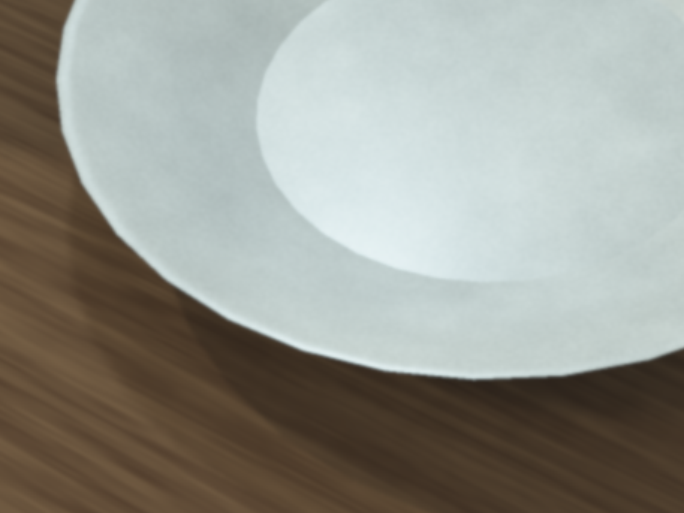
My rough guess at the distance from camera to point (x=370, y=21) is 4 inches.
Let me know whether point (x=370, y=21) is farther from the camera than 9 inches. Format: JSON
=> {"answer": true}
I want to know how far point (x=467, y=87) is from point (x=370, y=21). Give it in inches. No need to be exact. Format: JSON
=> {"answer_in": 1}
